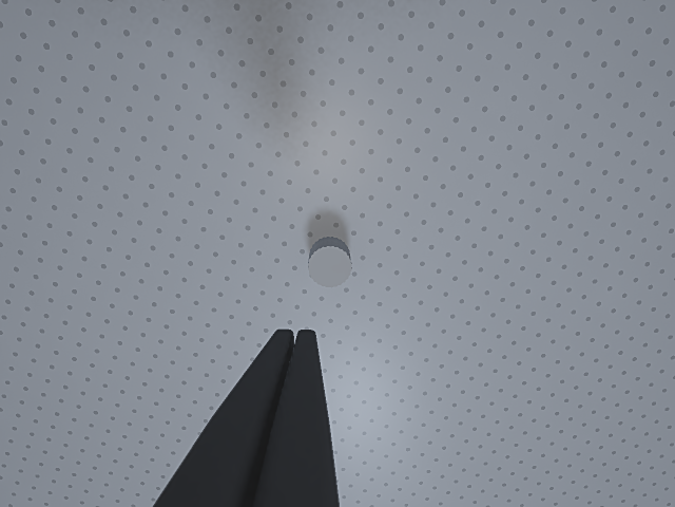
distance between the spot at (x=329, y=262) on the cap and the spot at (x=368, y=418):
92 mm
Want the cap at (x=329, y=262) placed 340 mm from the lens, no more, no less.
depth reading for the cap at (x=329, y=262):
167 mm
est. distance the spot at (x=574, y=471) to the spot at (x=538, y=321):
96 mm
